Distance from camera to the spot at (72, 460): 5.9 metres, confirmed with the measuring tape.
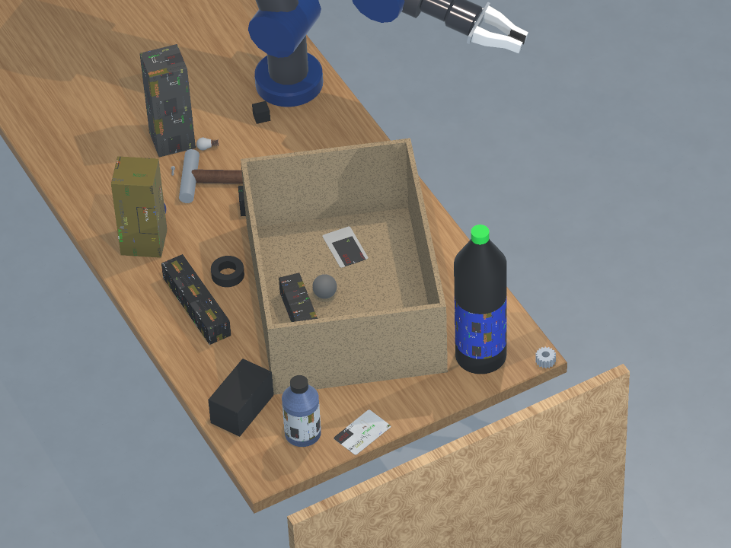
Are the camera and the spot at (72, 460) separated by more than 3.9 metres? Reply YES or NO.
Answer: YES.
